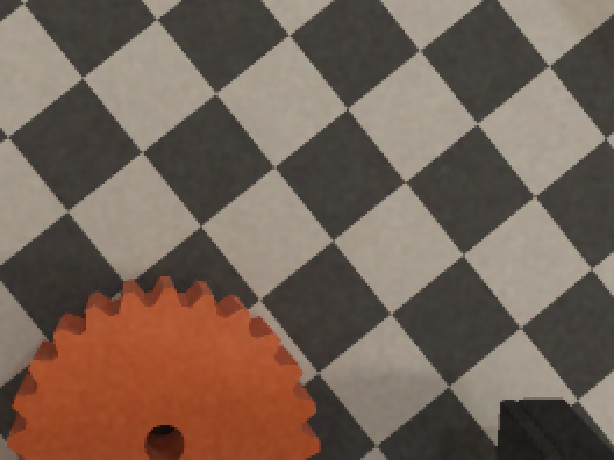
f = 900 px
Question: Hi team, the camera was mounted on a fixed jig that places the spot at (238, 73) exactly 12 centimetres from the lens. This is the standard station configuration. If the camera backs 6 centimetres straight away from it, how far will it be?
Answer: 18 centimetres

